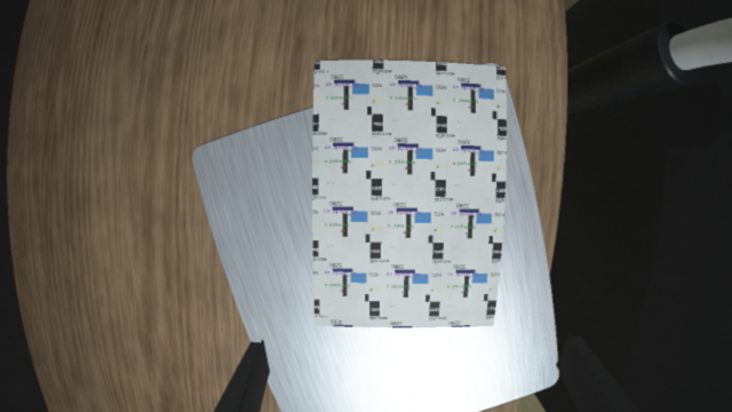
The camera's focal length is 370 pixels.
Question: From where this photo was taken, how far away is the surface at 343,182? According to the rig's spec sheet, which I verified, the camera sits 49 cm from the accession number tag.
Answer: 39 cm.

